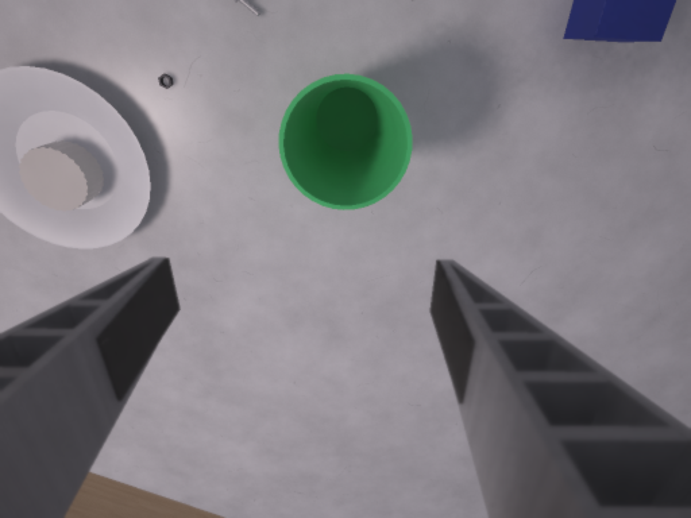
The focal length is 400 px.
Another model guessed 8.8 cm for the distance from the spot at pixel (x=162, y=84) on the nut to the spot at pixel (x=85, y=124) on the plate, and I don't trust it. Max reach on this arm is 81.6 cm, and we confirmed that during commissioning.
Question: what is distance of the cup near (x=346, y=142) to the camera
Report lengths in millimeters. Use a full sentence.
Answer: Seen from the camera, the cup near (x=346, y=142) lies at a depth of 343 mm.

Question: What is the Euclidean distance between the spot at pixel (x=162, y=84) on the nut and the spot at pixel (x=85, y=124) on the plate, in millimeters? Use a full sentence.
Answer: The direct distance between the spot at pixel (x=162, y=84) on the nut and the spot at pixel (x=85, y=124) on the plate works out to 79 mm.

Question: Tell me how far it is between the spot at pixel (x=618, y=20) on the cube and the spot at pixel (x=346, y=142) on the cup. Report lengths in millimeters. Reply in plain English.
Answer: Straight-line distance, the spot at pixel (x=618, y=20) on the cube to the spot at pixel (x=346, y=142) on the cup: 204 mm.

